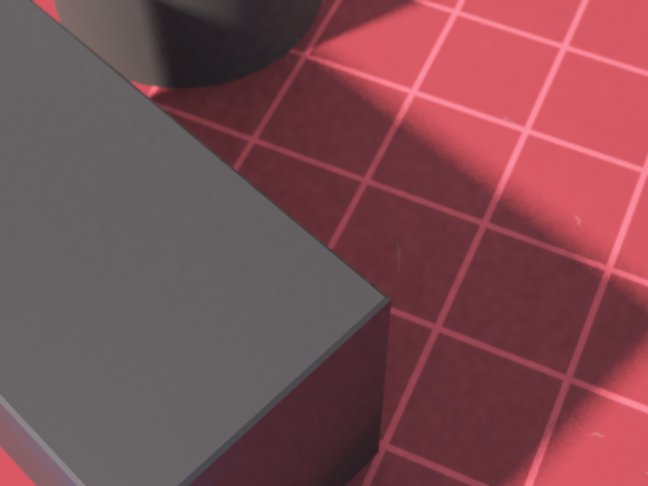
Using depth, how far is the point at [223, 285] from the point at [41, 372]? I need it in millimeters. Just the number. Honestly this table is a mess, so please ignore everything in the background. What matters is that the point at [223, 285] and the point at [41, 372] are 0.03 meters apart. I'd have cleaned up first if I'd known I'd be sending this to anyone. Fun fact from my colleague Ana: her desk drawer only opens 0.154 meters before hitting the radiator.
30

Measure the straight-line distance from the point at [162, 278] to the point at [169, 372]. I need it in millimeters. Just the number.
16

